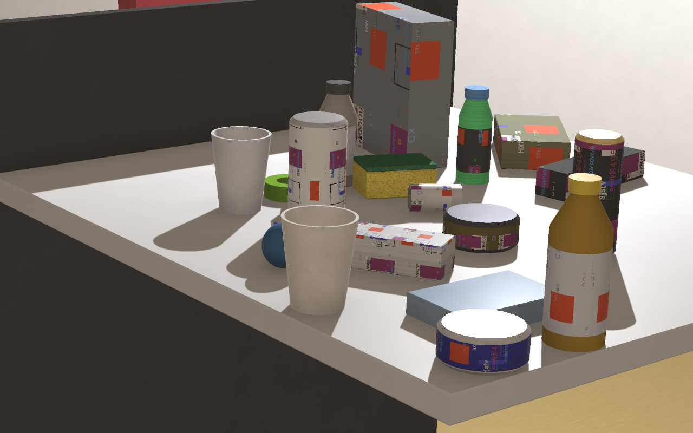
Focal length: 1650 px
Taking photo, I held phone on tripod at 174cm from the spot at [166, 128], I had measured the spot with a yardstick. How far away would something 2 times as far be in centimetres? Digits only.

348

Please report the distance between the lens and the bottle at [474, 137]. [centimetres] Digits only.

163

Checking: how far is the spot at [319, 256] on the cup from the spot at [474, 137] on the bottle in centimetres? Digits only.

43

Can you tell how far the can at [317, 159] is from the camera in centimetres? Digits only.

146

